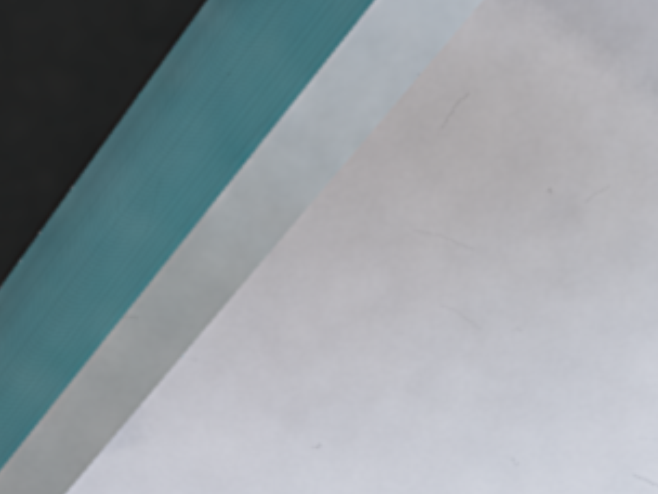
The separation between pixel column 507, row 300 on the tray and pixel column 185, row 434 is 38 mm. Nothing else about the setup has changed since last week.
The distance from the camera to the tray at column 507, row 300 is 130 mm.
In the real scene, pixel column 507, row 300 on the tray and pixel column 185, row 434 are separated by 38 mm, point to point.
